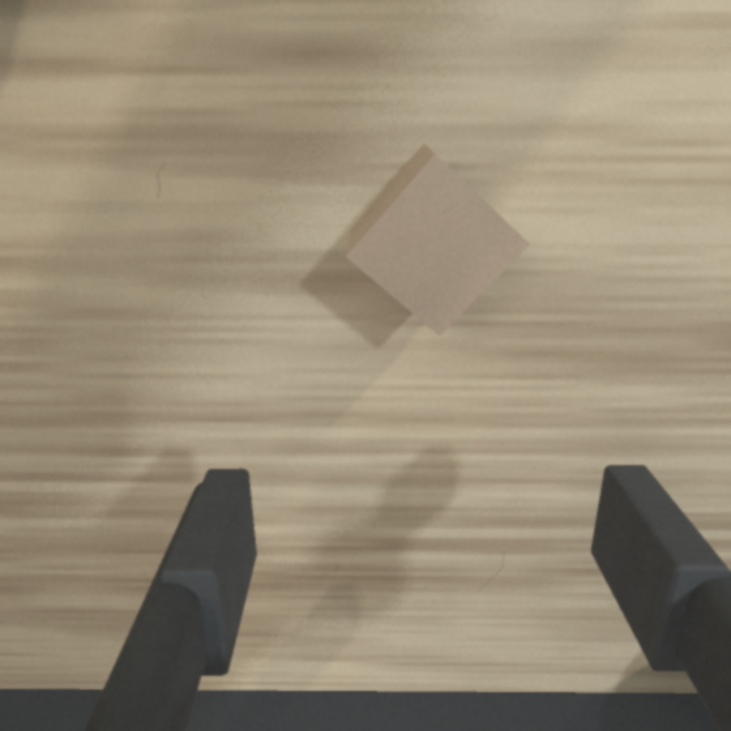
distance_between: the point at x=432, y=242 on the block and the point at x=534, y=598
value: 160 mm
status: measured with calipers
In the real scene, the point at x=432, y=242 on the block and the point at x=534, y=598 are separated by 160 mm, point to point.
